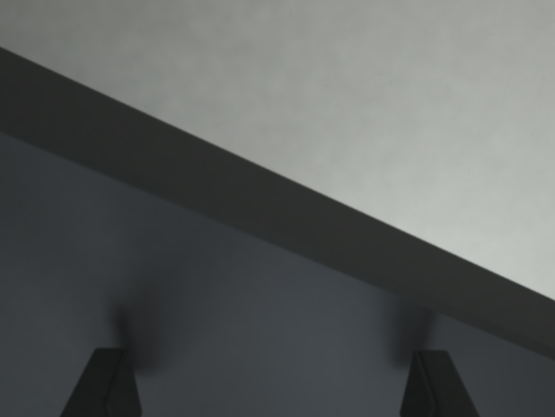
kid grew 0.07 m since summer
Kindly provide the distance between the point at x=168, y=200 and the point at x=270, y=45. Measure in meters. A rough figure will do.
Approx. 0.82 m

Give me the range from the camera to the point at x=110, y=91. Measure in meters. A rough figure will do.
Approx. 0.89 m

